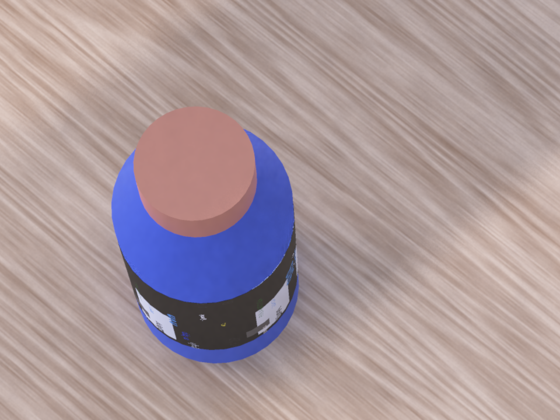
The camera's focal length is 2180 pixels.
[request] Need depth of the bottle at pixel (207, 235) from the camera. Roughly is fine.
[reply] 55 centimetres.
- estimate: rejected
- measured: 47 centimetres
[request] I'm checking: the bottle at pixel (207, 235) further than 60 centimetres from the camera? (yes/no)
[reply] No.
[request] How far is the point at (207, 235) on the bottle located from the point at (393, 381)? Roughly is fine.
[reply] 9 centimetres.
